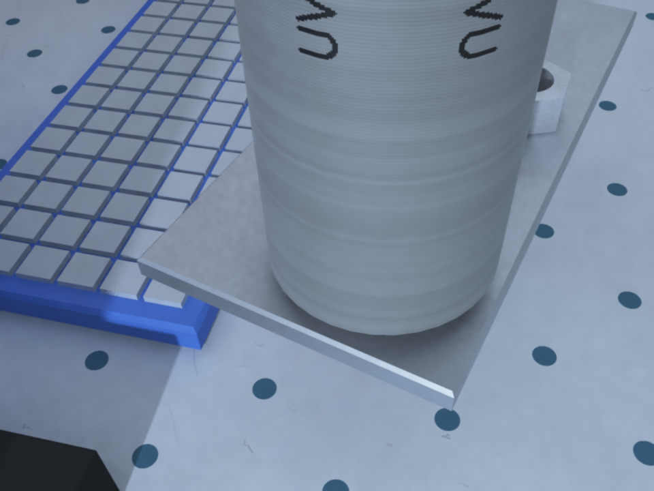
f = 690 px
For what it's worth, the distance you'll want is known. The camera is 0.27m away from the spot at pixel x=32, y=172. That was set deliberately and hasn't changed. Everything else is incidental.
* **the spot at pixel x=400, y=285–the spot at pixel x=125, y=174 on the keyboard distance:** 0.17m
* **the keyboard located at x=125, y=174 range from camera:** 0.27m
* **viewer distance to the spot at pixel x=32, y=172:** 0.27m
